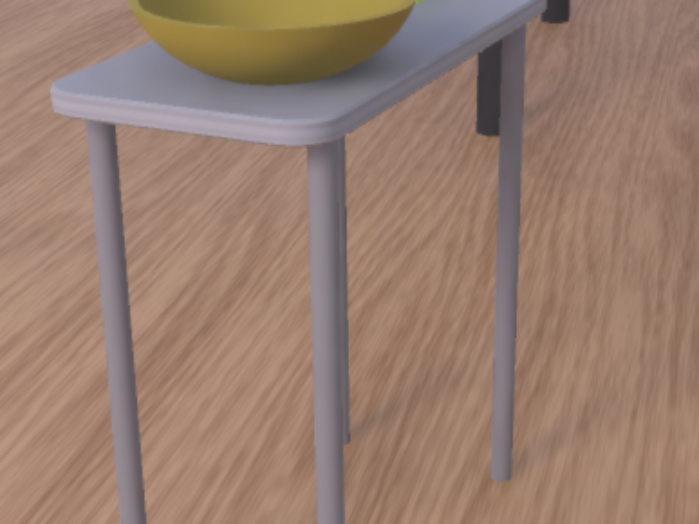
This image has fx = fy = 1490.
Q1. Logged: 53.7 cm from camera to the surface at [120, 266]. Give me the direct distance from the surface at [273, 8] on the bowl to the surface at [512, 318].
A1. About 20.5 cm.

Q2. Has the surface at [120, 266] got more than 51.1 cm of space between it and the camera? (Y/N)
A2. Y.

